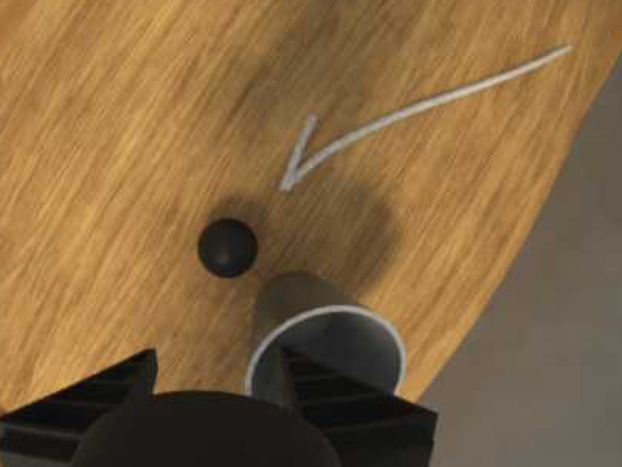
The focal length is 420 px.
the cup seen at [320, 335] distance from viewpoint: 31 cm
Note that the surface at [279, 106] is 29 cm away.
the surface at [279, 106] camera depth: 29 cm
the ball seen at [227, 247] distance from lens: 26 cm
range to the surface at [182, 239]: 29 cm
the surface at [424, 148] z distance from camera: 32 cm
